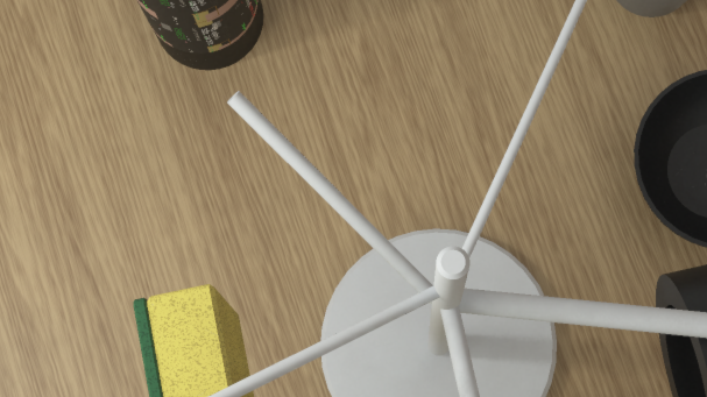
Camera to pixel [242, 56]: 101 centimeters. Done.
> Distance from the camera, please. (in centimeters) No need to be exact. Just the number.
101
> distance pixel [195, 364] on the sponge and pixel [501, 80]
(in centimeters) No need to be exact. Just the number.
42
